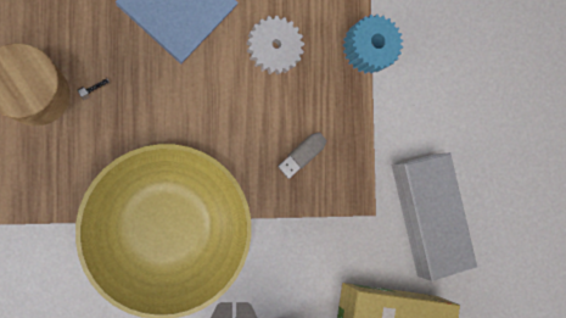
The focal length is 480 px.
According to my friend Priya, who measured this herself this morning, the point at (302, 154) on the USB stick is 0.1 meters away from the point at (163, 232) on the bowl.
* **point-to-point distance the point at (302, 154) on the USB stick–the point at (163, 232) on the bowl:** 0.1 meters.
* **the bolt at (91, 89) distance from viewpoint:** 0.28 meters.
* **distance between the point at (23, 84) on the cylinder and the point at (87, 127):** 0.05 meters.
